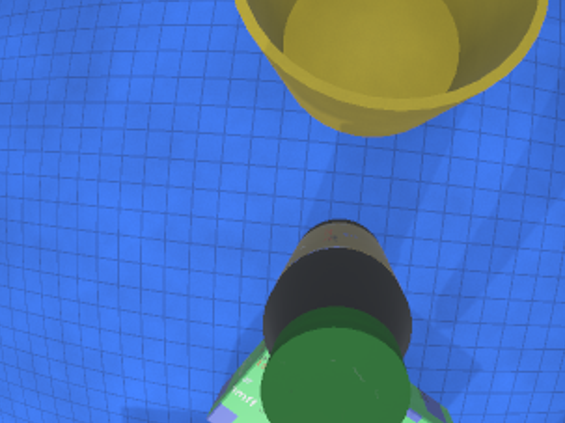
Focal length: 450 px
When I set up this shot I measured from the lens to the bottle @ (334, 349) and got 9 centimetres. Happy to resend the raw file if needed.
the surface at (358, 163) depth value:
22 centimetres
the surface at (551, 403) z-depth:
22 centimetres
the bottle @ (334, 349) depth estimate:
9 centimetres
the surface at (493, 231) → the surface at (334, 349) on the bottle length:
16 centimetres
